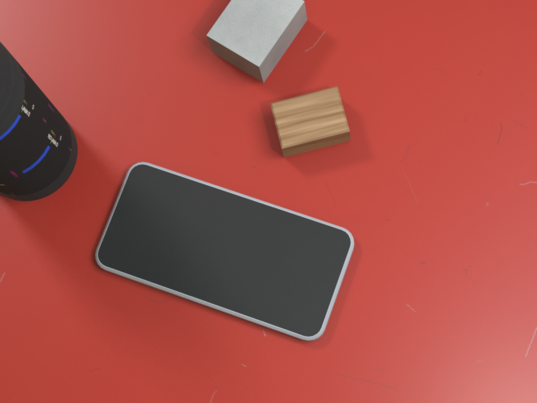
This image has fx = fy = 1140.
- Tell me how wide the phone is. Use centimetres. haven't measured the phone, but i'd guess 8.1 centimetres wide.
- roughly 7.3 centimetres
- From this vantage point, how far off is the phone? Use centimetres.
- roughly 70.4 centimetres
